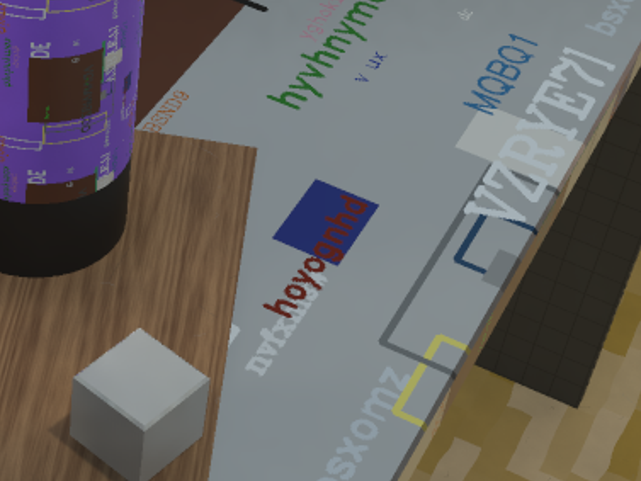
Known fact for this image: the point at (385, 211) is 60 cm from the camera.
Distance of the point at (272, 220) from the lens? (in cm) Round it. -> 59 cm
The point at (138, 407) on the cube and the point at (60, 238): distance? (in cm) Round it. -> 8 cm
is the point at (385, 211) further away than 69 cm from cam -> no
